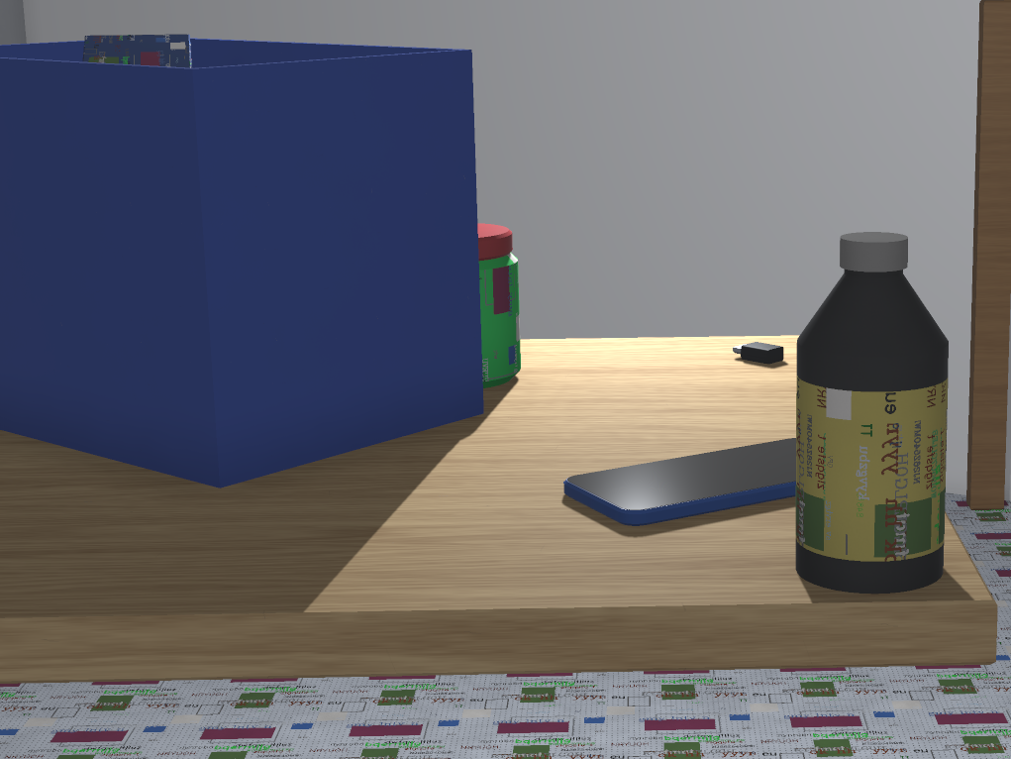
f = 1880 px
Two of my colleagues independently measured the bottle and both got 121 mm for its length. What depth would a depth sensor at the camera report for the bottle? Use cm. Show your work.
True size = 12.1 cm (from the question)
Endpoints: (871, 593), (873, 232)
Apparent size = sqrt((873 - 871)^2 + (593 - 232)^2) = 361 px
Distance = focal length * true size / apparent size = 1880 * 12.1 / 361 = 63.0 cm
